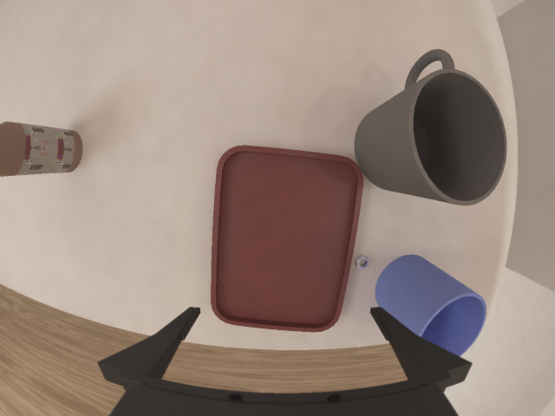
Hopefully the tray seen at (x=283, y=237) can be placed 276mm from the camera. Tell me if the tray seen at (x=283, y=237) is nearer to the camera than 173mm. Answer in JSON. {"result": false}
